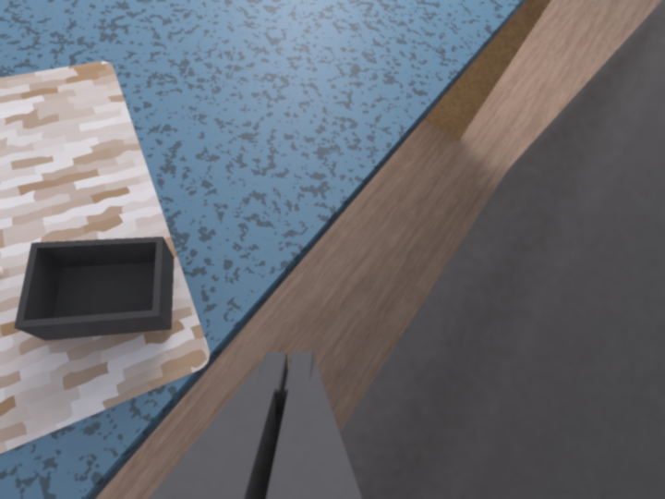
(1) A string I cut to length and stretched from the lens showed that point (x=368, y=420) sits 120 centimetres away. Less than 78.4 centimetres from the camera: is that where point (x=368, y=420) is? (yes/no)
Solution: no
